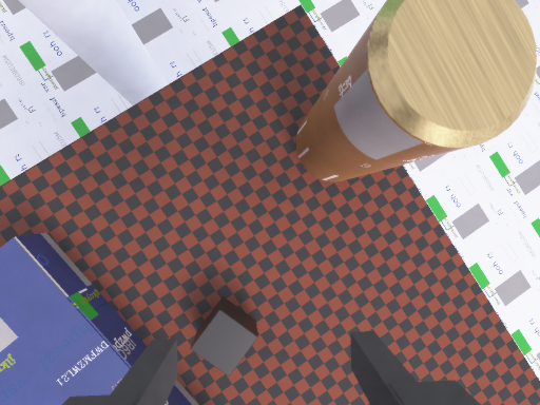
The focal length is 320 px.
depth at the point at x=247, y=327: 191 millimetres
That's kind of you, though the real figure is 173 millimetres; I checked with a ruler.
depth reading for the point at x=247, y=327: 173 millimetres
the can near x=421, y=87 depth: 80 millimetres
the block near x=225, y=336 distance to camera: 169 millimetres
